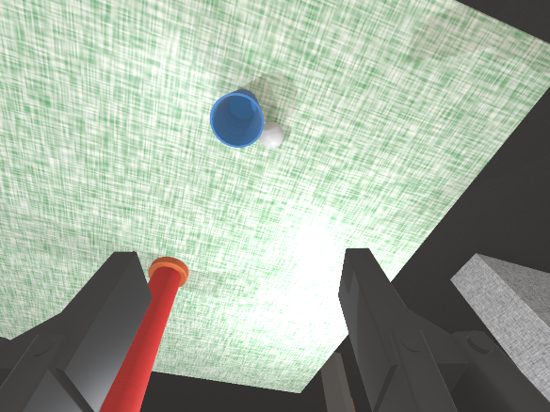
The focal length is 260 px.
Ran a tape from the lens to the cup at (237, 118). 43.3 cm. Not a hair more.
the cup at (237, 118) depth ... 43.3 cm.
